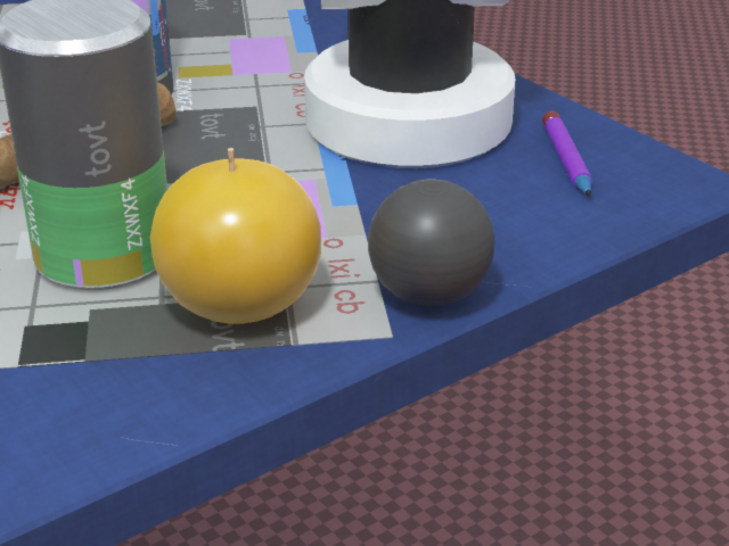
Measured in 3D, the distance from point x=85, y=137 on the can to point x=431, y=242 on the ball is 15.4 cm.
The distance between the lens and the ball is 52.3 cm.
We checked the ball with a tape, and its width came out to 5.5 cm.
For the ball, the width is 5.5 cm.
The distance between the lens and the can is 52.9 cm.
